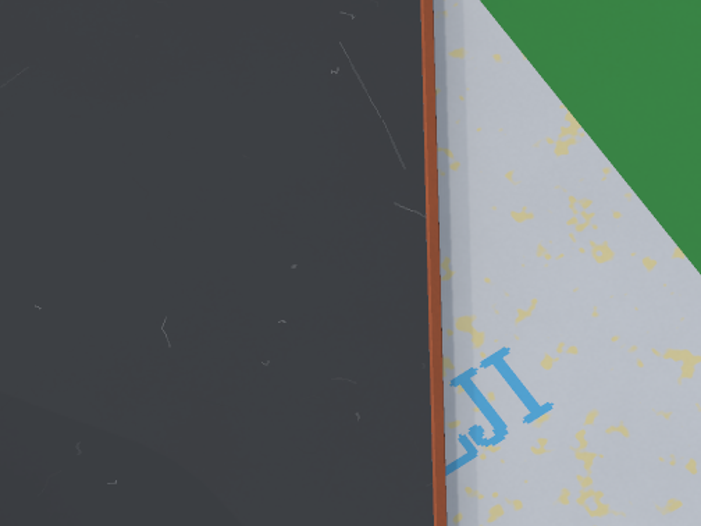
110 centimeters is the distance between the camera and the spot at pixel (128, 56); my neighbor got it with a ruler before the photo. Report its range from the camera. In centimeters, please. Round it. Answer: 110 centimeters
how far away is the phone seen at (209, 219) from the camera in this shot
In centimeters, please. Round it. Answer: 108 centimeters
